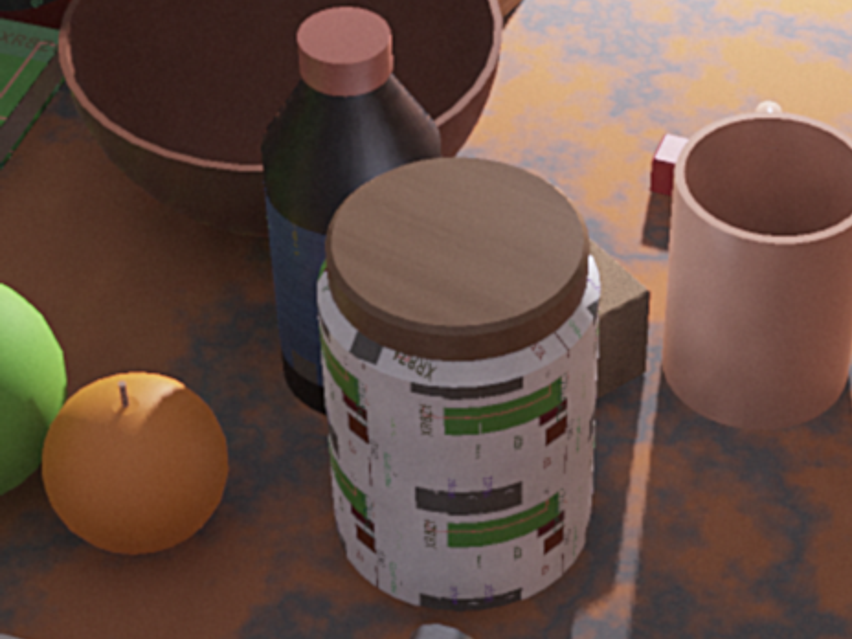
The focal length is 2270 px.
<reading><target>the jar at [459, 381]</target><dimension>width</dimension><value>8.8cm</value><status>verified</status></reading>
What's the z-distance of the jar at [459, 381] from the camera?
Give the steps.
Real size ≈ 8.8 cm, as given
Edges: (325, 384), (595, 384)
Apparent size = 595 - 325 = 270 px
Distance = focal length * real size / apparent size = 2270 * 8.8 / 270 = 74.0 cm
